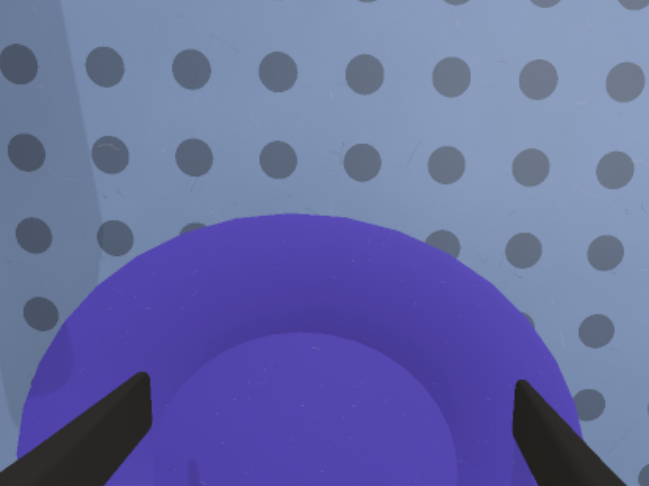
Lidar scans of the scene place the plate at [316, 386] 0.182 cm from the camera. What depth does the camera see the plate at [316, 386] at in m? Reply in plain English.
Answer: That 0.182 cm doesn't fit this picture. I'd estimate 0.182 metres.
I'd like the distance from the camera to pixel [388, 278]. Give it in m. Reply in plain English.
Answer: 0.166 metres.
